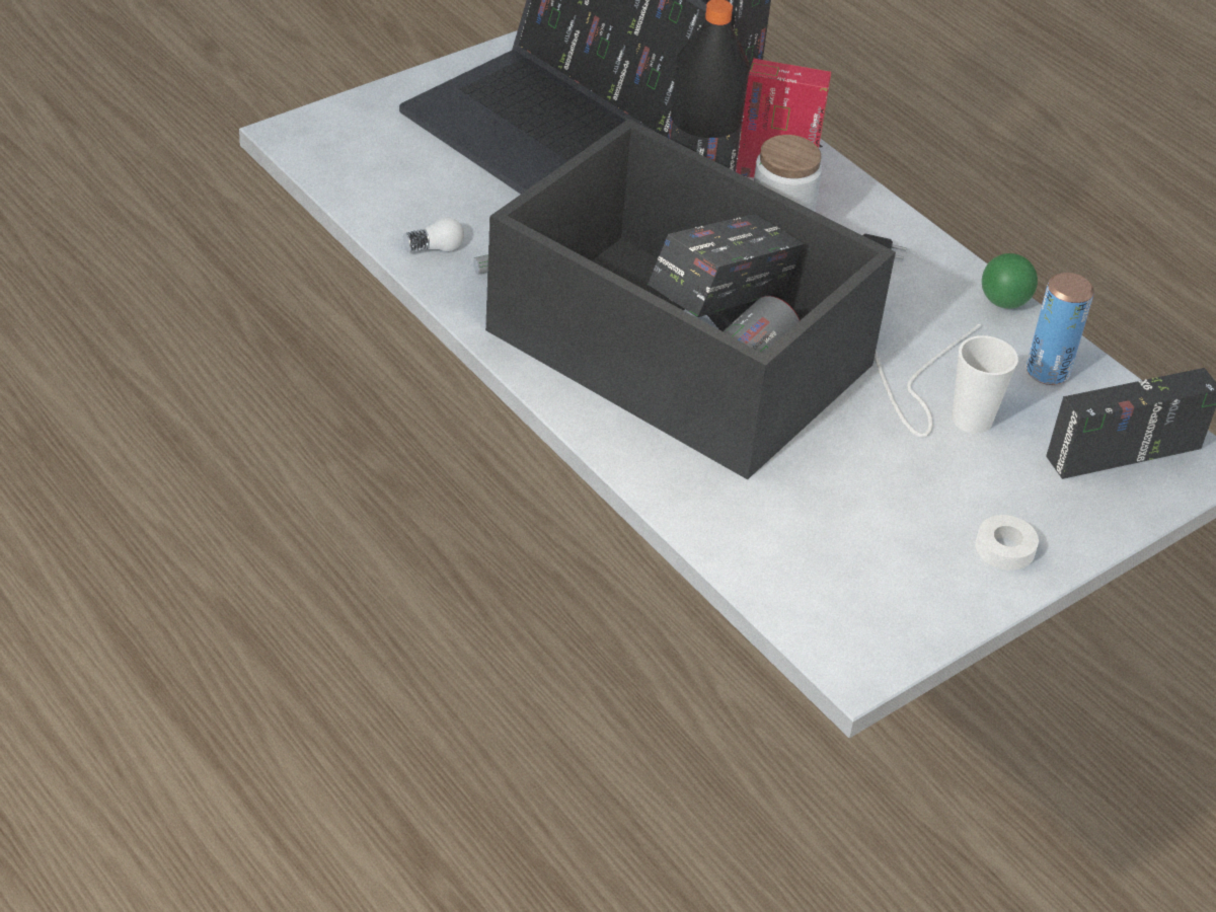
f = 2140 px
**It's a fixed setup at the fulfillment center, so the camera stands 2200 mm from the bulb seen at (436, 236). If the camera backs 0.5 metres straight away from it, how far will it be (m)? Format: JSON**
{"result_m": 2.7}

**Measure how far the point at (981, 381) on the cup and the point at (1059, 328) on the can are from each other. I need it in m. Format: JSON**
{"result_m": 0.12}

